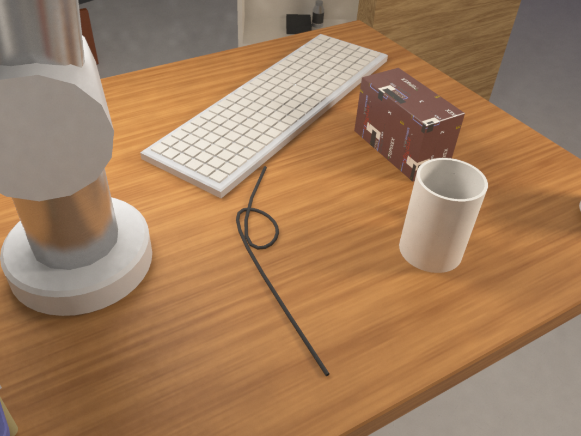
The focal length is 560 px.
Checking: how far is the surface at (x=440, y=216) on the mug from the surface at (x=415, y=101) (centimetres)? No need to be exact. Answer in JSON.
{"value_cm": 20}

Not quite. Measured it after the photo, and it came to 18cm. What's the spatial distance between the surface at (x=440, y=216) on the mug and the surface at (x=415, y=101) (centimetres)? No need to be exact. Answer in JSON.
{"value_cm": 18}

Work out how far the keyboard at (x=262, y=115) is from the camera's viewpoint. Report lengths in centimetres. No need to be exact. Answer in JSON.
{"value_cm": 69}

